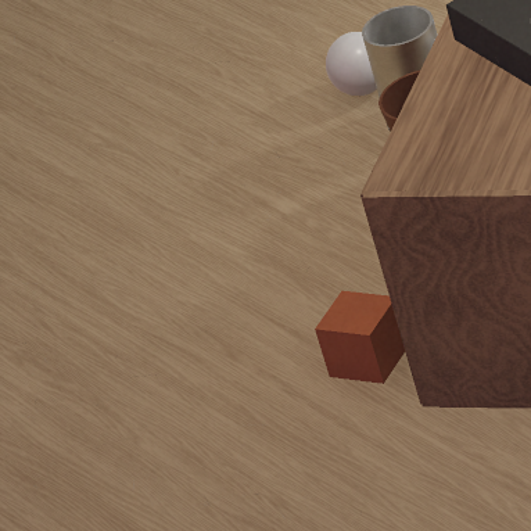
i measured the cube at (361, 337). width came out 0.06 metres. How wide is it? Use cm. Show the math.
True span = 6.0 cm (given)
No estimate is needed, so the answer is 6.0 cm.
